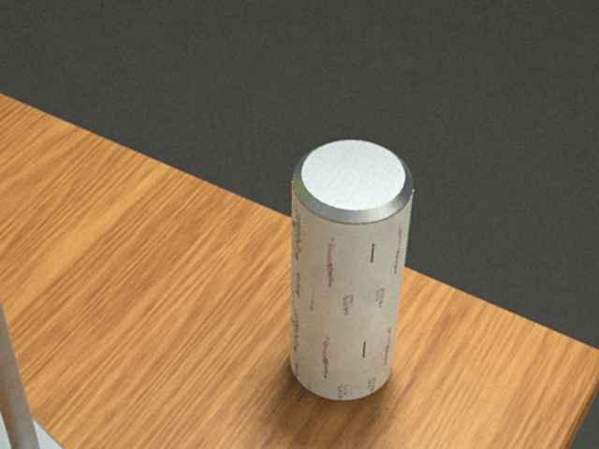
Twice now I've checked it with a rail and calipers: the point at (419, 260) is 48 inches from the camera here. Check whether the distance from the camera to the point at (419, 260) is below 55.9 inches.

yes

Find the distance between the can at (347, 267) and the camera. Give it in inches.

14.7 inches

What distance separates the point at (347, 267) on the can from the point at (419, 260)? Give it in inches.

33.6 inches

